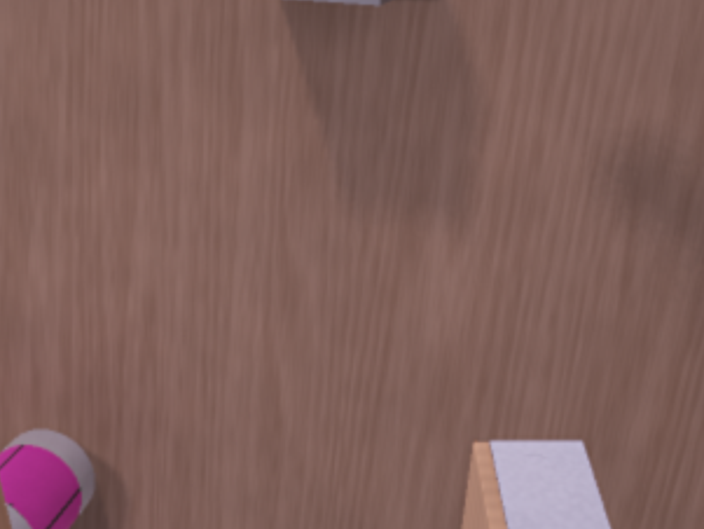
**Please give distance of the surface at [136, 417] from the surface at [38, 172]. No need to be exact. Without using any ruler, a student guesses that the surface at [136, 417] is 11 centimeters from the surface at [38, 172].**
Approximately 12 centimeters

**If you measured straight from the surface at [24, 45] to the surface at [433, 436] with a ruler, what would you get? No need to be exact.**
Approximately 24 centimeters

